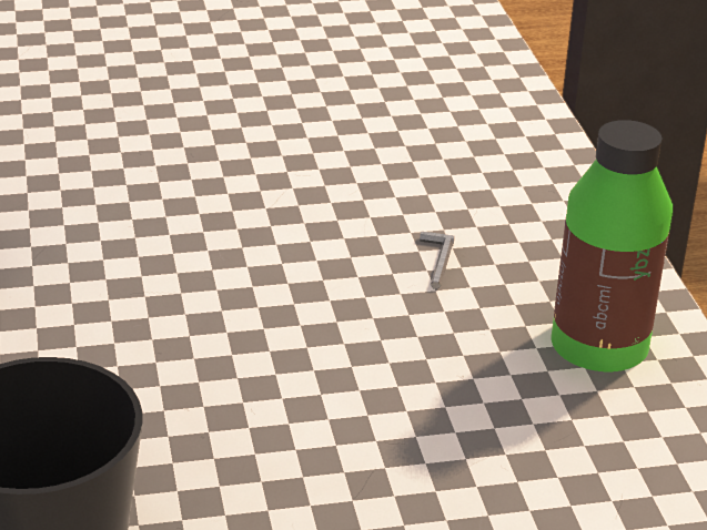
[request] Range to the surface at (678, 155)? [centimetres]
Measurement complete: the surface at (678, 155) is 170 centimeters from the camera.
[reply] 170
